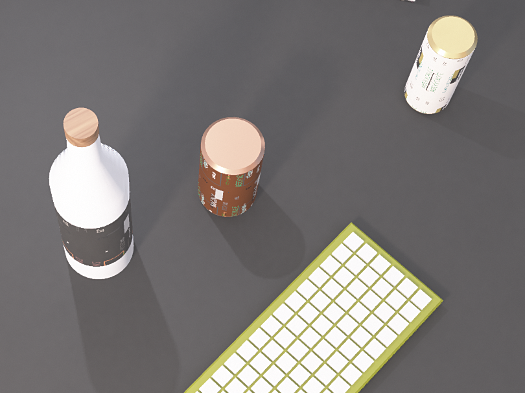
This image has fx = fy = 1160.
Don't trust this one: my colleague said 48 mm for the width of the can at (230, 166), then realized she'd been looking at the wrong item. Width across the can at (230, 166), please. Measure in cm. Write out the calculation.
Distance ≈ 119.5 cm
Edges: (200, 162), (261, 171)
Apparent size = √((261 − 200)² + (171 − 162)²) = 62 px
True size = distance × apparent size / focal length = 119.5 × 62 / 1160 = 6.4 cm
